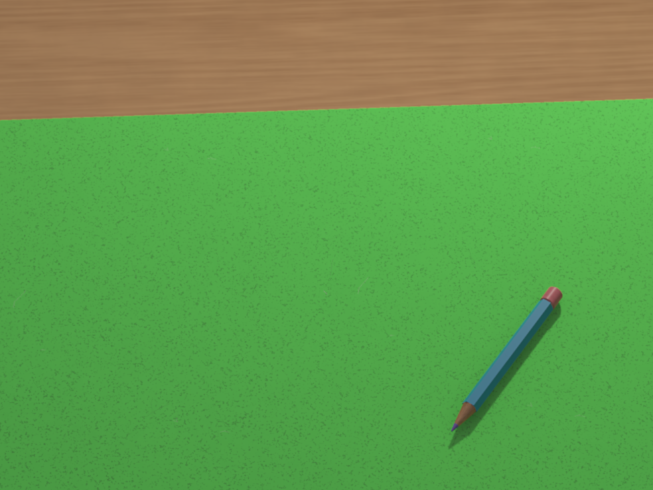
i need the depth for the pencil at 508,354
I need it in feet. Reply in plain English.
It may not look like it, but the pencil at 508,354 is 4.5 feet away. From what you told me, 4.5 feet.
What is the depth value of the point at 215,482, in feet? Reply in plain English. 4.3 feet from the camera.
